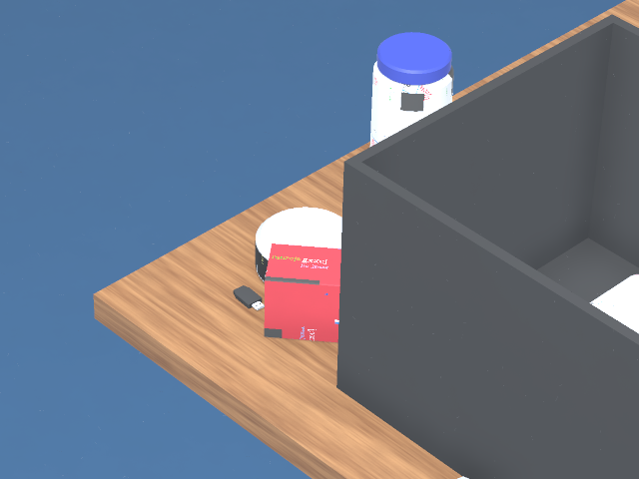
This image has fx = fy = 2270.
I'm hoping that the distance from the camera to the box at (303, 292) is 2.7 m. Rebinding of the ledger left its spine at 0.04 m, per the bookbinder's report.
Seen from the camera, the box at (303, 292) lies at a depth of 1.8 m.
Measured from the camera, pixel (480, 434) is 1.67 m away.
